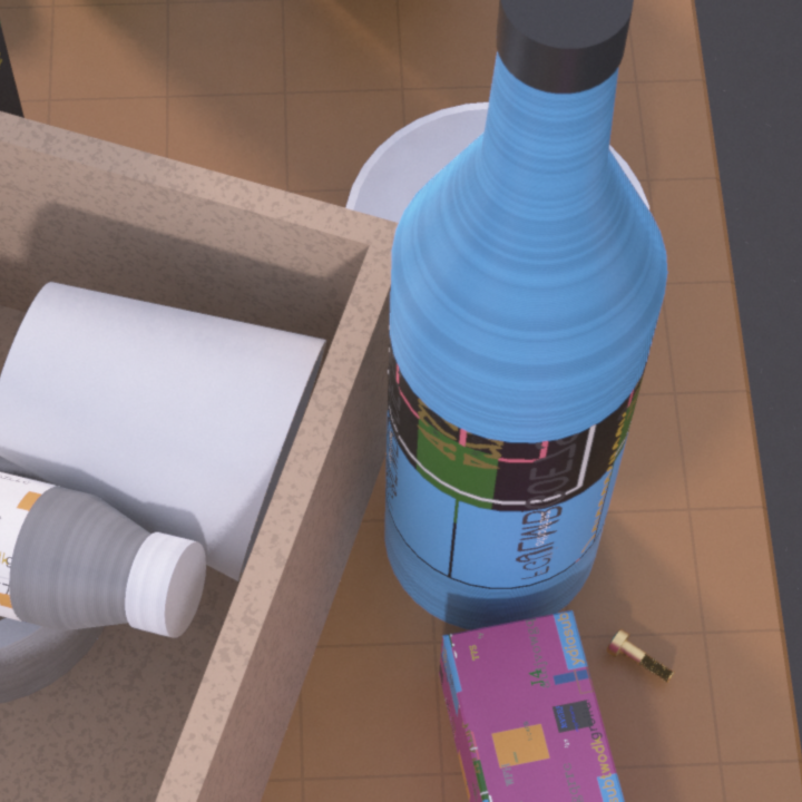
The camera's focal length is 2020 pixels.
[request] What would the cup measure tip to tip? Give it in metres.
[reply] 0.093 m
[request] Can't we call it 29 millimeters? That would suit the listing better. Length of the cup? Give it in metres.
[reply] 0.093 m
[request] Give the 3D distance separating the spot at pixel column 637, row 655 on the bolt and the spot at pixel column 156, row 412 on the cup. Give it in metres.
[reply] 0.193 m
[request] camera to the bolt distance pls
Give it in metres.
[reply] 0.693 m
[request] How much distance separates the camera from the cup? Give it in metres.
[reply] 0.619 m
